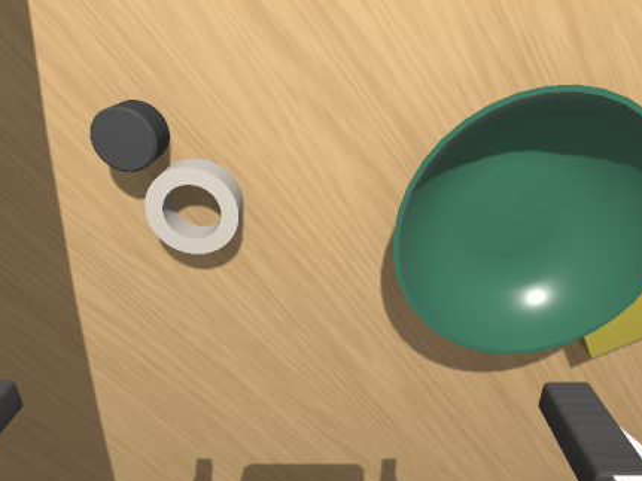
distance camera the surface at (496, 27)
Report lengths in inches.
9.8 in.
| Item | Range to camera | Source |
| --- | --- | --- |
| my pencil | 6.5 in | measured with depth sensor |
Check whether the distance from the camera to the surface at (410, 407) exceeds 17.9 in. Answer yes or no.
No.
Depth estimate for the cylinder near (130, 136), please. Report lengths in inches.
9.8 in.
